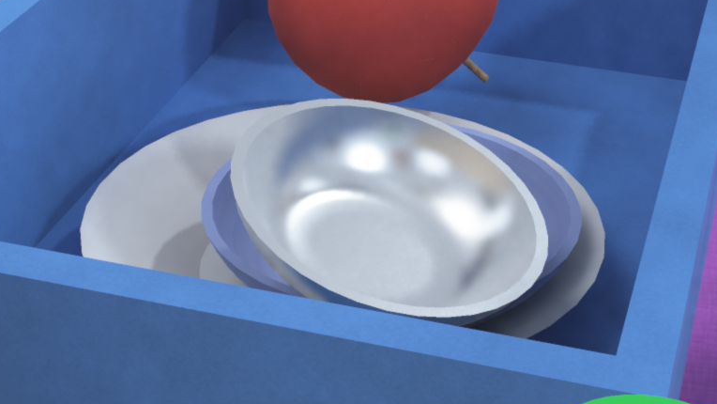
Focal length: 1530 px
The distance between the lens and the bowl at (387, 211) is 0.4 m.
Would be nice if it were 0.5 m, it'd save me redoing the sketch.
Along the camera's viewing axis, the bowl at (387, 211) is 0.4 m out.
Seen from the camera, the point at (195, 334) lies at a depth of 0.3 m.
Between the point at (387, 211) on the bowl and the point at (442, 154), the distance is 0.02 m.
